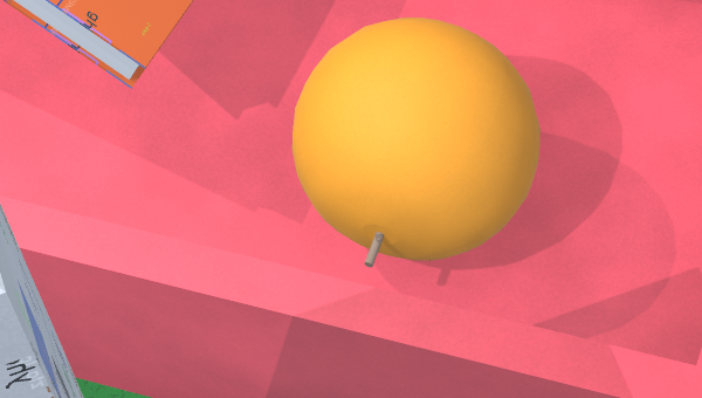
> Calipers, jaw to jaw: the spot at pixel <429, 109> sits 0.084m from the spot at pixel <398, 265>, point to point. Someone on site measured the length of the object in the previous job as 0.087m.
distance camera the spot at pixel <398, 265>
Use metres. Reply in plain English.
0.877m from the camera.
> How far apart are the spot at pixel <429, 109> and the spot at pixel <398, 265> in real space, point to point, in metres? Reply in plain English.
I get 0.084m.
